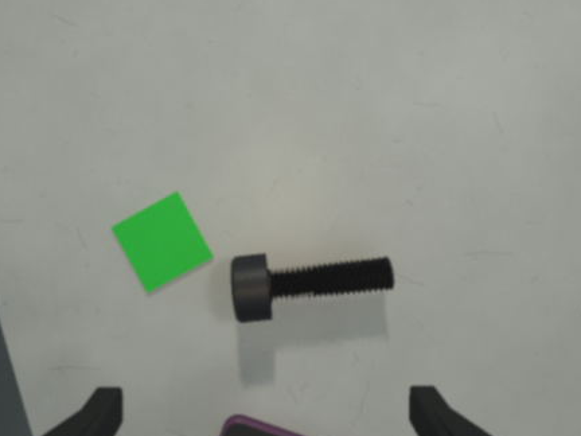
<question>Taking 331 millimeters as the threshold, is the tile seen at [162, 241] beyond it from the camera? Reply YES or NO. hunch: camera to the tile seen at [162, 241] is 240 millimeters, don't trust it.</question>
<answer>NO.</answer>
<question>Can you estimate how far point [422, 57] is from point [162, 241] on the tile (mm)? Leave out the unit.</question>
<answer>198</answer>
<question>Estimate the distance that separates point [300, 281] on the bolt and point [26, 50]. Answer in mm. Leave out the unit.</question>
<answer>220</answer>
